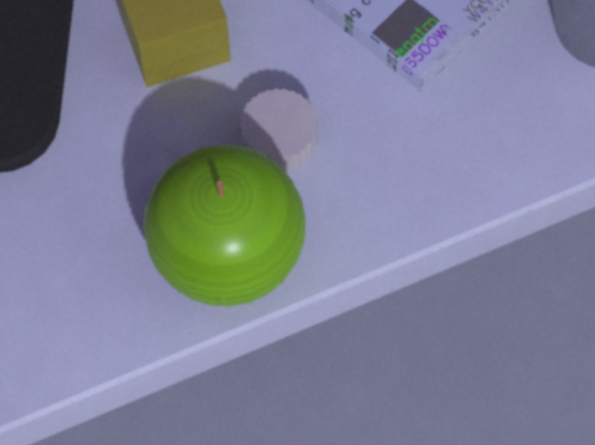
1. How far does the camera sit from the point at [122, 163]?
89.7 cm
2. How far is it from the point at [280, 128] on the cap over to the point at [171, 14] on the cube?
6.5 cm
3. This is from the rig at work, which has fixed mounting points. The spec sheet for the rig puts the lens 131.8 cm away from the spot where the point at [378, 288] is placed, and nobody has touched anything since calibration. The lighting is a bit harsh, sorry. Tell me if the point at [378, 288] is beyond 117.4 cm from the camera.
yes
